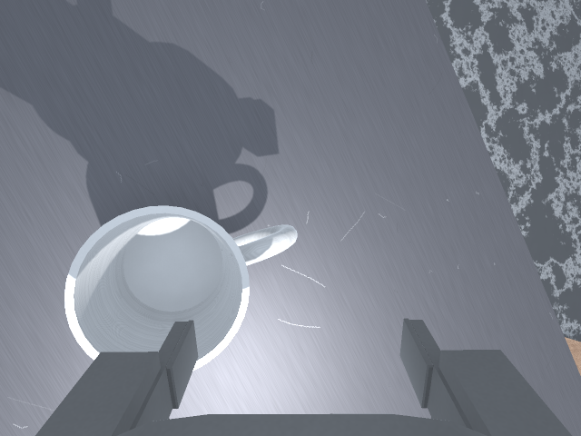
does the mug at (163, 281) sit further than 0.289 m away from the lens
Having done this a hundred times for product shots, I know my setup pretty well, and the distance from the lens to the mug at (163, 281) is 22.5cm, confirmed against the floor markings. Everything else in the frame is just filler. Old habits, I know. nope
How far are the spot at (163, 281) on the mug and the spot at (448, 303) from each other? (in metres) 0.231
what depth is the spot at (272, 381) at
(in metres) 0.248
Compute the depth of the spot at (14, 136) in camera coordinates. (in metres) 0.207
